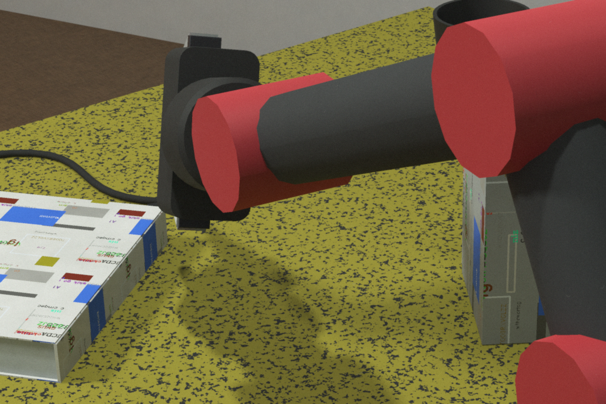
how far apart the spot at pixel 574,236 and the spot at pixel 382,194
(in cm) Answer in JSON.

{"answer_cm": 57}

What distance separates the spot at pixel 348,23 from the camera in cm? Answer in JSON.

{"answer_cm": 381.9}

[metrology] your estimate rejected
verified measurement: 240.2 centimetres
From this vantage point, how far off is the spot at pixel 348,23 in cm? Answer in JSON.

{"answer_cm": 240.2}

